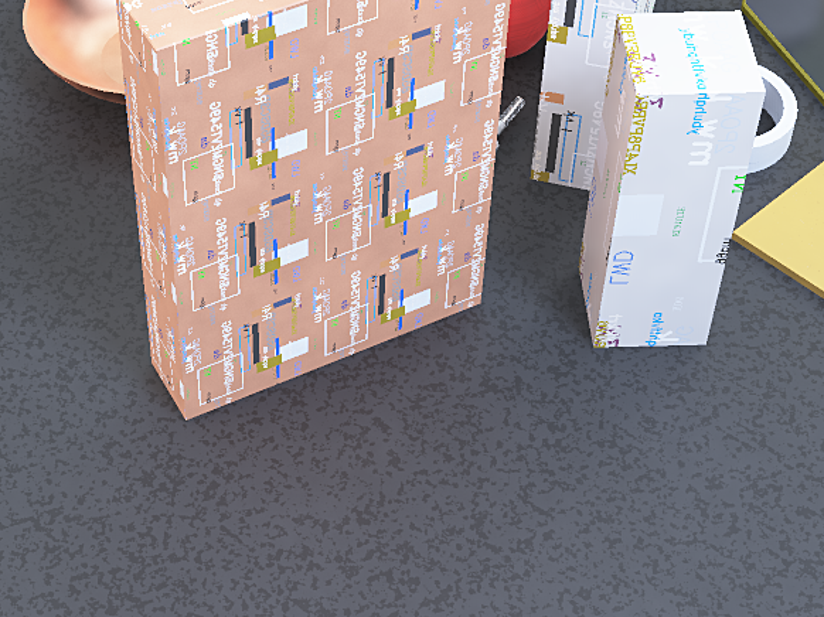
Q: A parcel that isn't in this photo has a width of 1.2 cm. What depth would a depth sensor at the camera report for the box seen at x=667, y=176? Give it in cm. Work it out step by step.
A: Physical size: about 8.7 cm
Edges: (593, 168), (740, 190)
Size in pixels = sqrt((740 - 593)^2 + (190 - 168)^2) = 149 px
Focal length: about 1830 px
Distance from the camera = focal length * physical size / size in pixels = 1830 * 8.7 / 149 = 106.9 cm
